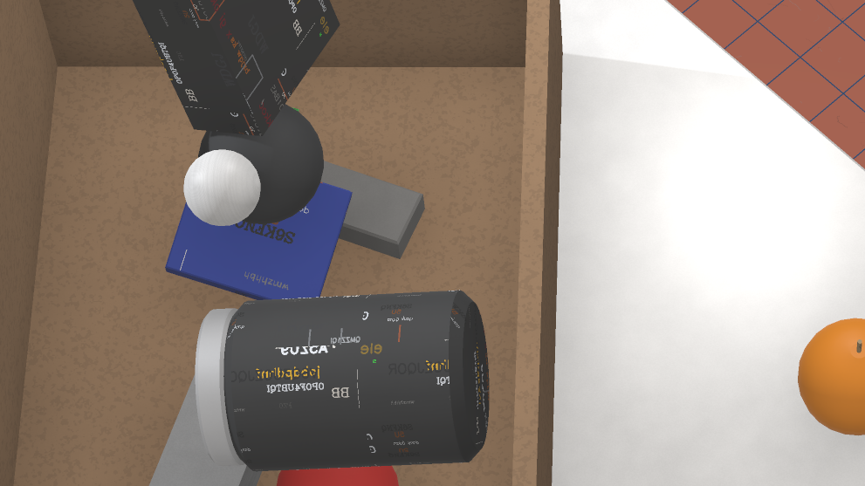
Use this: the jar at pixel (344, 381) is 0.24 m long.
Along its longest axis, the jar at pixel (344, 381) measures 0.24 m.
